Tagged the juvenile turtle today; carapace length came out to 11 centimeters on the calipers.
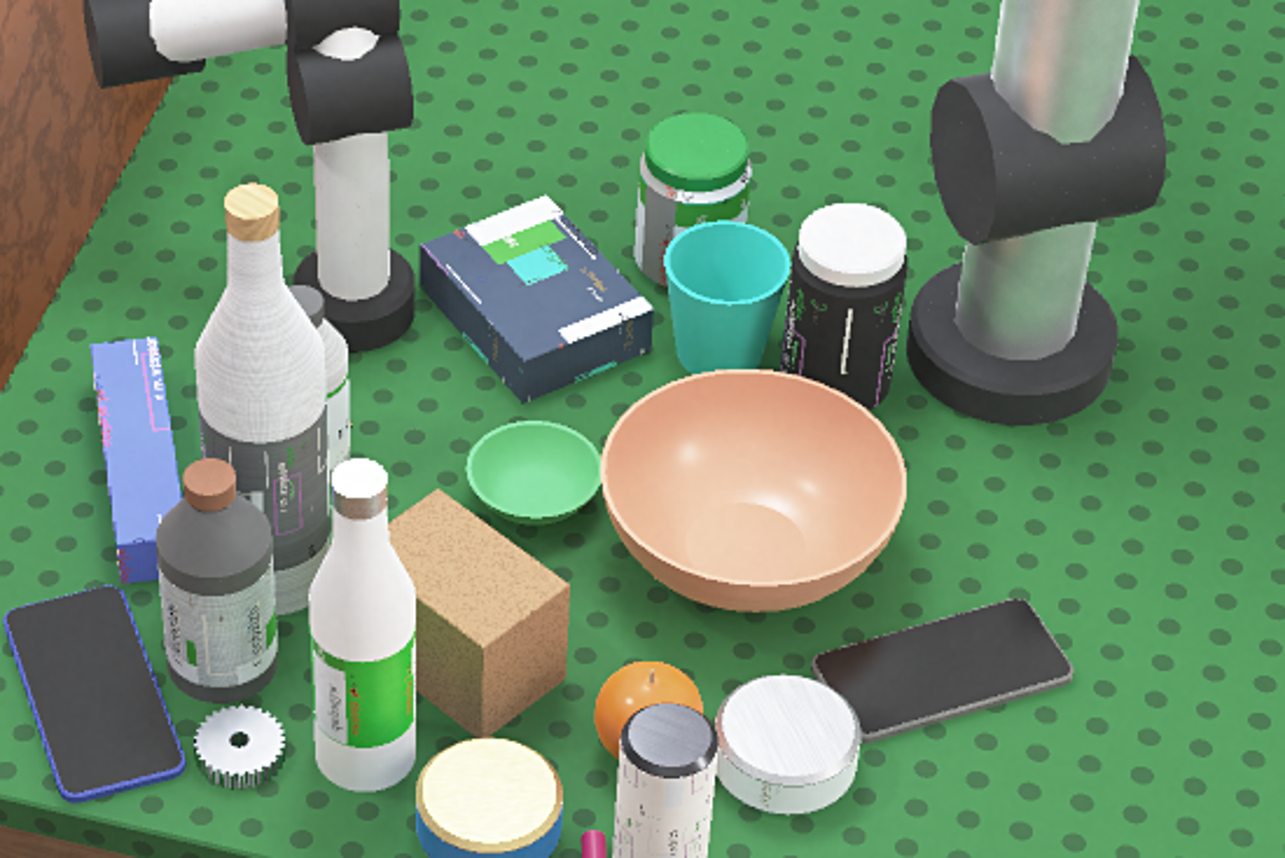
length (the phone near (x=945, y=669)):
14 centimeters
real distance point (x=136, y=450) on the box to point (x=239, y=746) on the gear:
23 centimeters
